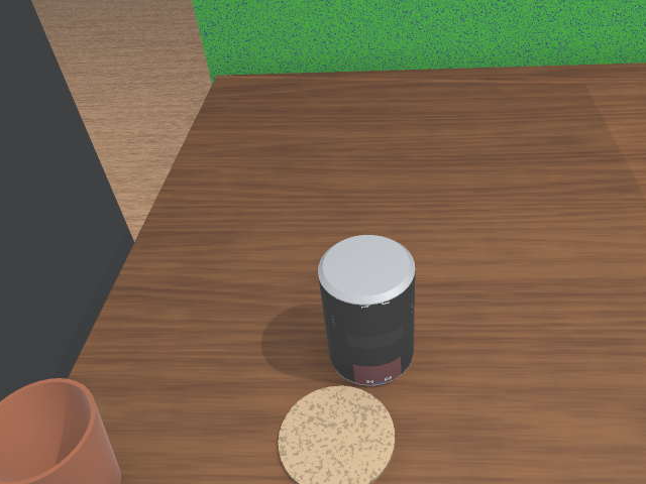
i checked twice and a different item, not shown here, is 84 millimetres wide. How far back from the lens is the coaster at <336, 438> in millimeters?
443 millimetres.
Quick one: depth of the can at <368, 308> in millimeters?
410 millimetres.
